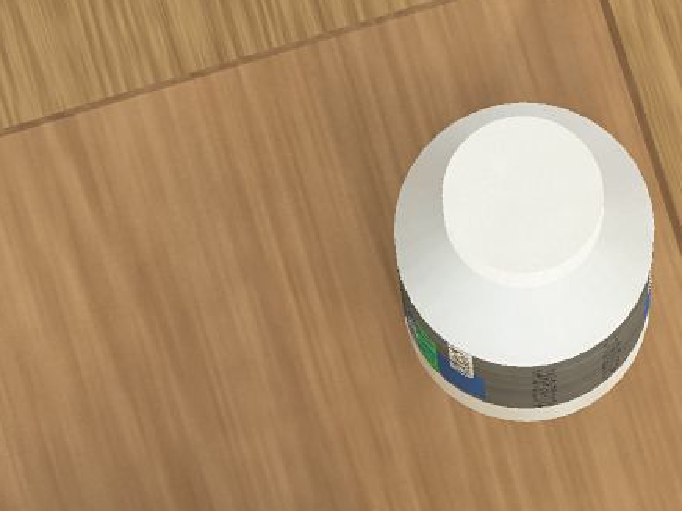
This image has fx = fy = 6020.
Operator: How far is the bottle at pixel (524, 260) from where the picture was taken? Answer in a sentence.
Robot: It's 1117 millimetres away.
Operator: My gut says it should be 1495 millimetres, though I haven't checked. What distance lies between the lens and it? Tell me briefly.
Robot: 1117 millimetres, roughly.
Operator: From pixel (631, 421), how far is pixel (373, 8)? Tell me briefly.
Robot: ~878 millimetres
